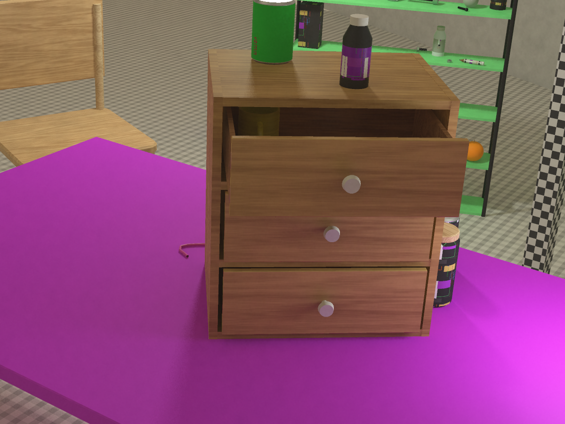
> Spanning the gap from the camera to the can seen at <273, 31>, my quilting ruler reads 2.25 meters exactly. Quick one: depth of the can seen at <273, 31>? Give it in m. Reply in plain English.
The camera is 2.25 meters from the can seen at <273, 31>.
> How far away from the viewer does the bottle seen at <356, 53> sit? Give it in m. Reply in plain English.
It's 2.11 meters away.
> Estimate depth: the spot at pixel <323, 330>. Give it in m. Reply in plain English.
Depth: 2.29 meters.
